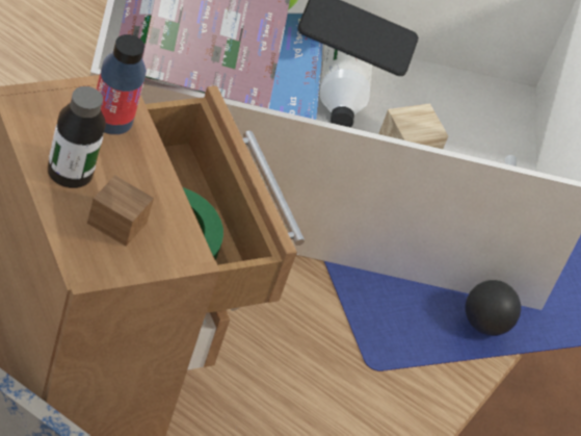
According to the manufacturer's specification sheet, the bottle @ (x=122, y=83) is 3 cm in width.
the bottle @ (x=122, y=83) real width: 3 cm
